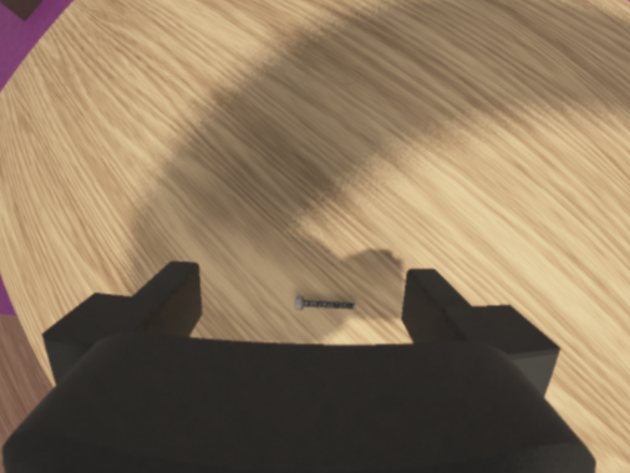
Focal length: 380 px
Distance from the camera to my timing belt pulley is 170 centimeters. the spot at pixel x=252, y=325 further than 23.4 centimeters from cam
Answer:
No
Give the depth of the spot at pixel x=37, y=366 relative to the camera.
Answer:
54.3 centimeters
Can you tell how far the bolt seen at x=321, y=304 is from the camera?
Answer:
19 centimeters
